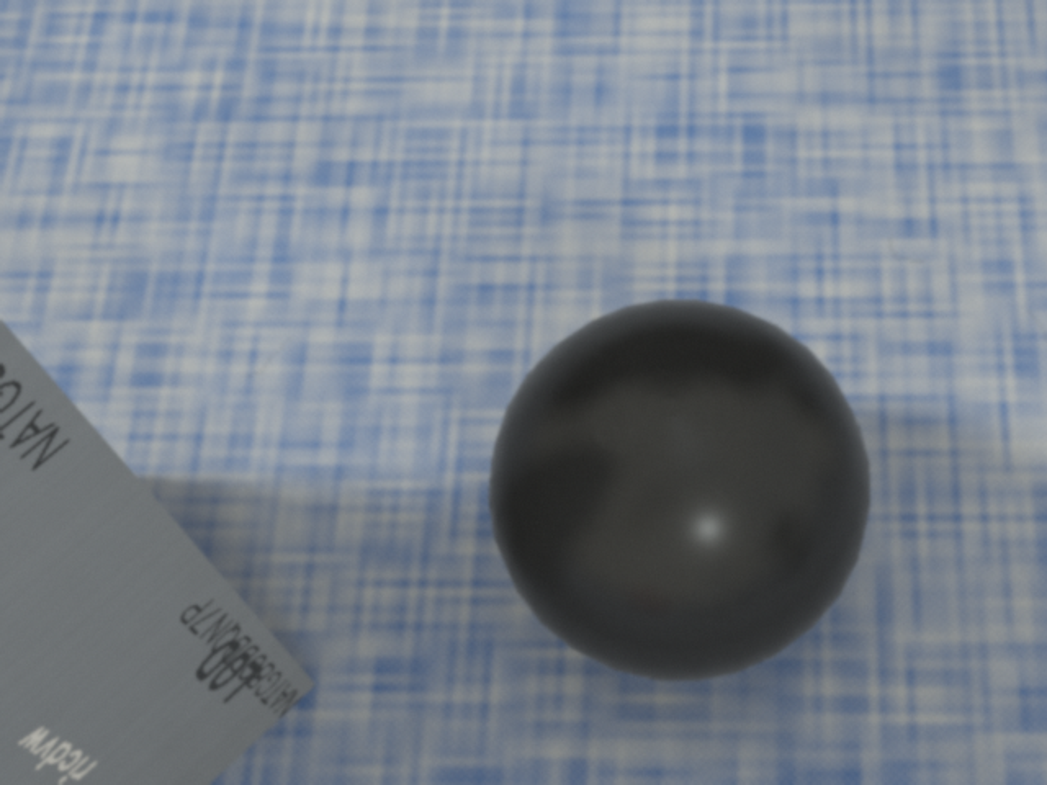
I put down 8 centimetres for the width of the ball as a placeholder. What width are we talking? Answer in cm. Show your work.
Depth ≈ 28.3 cm
Opposite edges: (509, 575), (848, 405)
Span in pixels = √((848 − 509)² + (575 − 405)²) = 379 px
Focal length ≈ 1690 px
Actual span = depth × span in pixels / focal length = 28.3 × 379 / 1690 = 6.3 cm
